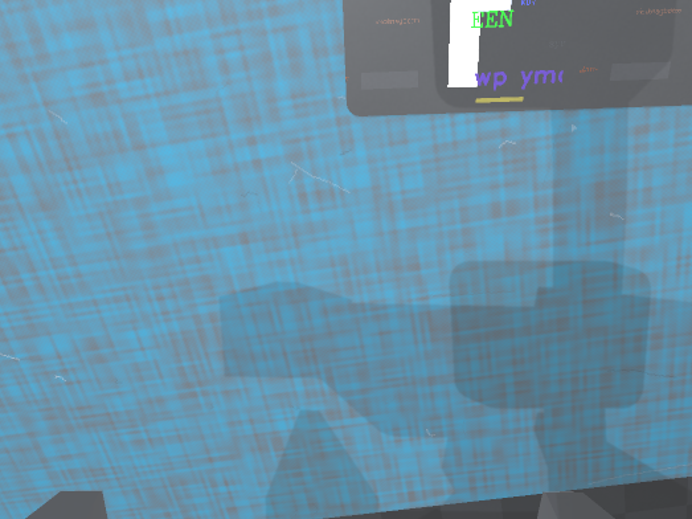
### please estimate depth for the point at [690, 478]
~219 mm

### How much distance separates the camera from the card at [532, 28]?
~154 mm

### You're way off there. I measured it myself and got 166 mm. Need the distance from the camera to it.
166 mm

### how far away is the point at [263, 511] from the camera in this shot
~243 mm

